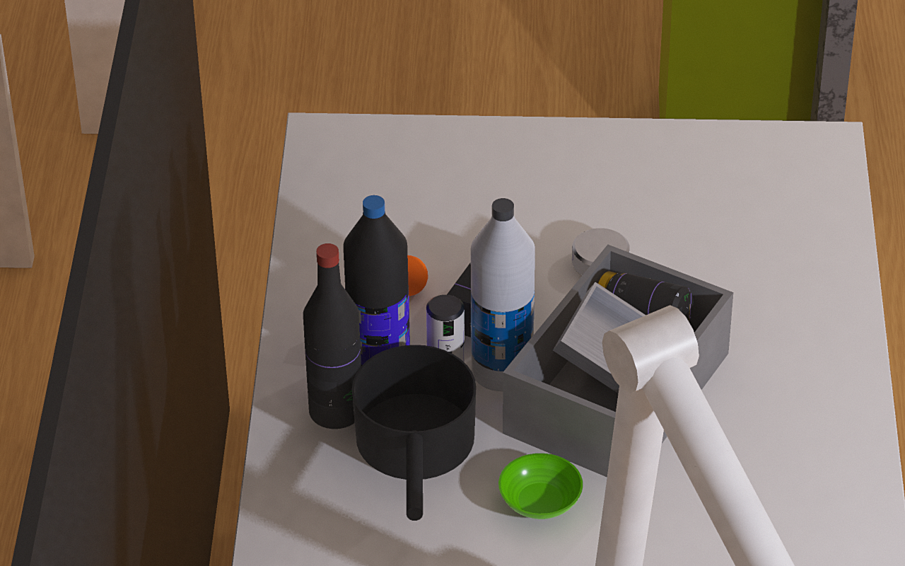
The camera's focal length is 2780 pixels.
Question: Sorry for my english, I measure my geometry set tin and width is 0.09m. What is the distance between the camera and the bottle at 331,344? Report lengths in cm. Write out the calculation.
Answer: Real size ≈ 7.5 cm
Opposite edges: (304, 337), (359, 334)
Size in the image = √((359 - 304)² + (337 - 334)²) = 55 px
Distance = focal length · real size / size in the image = 2780 · 7.5 / 55 = 379.1 cm
